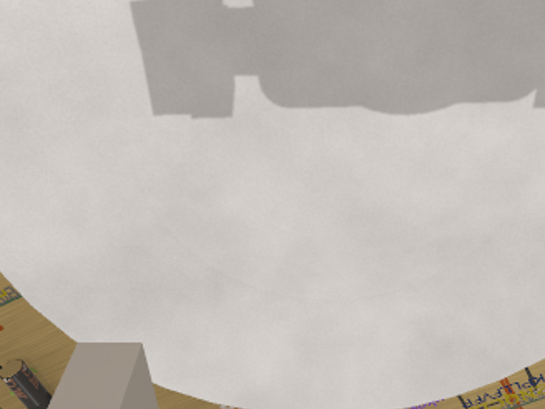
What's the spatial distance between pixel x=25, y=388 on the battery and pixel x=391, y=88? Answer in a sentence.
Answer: The segment joining pixel x=25, y=388 on the battery and pixel x=391, y=88 has a length of 20 centimetres.
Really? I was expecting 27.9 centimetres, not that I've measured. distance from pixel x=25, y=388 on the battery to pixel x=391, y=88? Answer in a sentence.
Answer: Between pixel x=25, y=388 on the battery and pixel x=391, y=88, the distance is 20 centimetres.
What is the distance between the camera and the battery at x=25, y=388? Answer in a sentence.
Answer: The z-distance from the camera to the battery at x=25, y=388 is 26.5 centimetres.
